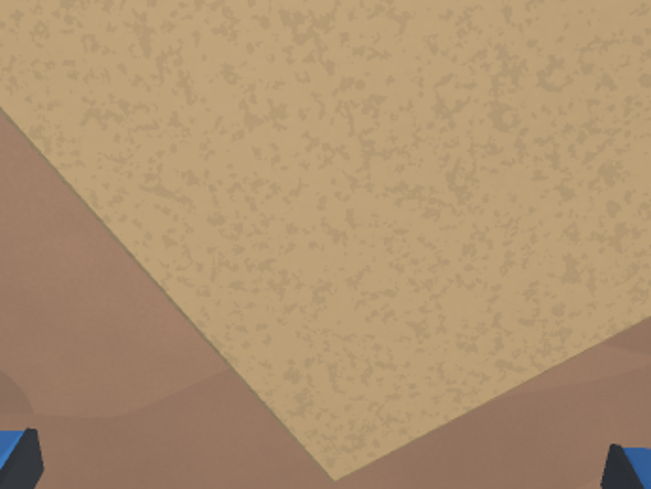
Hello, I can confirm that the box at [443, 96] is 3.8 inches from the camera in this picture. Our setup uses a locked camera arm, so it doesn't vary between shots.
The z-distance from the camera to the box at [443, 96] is 3.8 inches.
